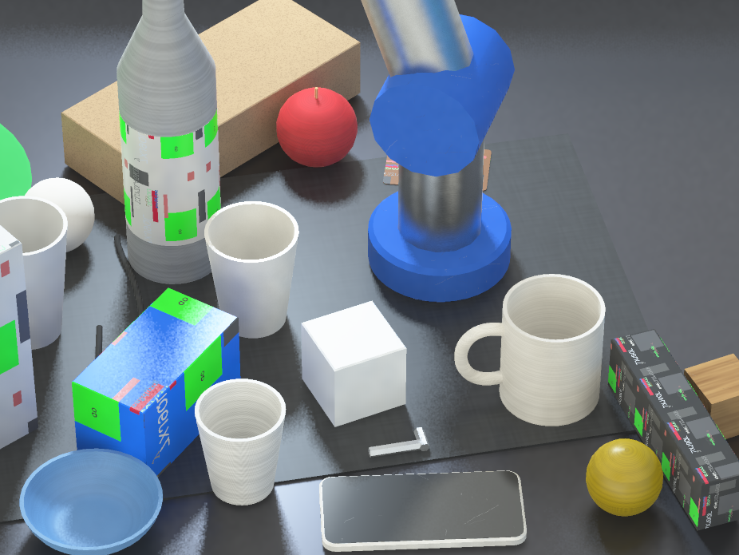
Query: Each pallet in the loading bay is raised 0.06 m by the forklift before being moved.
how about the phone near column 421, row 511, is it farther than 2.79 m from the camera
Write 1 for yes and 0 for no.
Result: 0
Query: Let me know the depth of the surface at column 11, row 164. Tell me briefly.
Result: It's about 2.65 m away.
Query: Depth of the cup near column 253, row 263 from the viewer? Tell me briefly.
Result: The cup near column 253, row 263 sits about 2.45 m away.
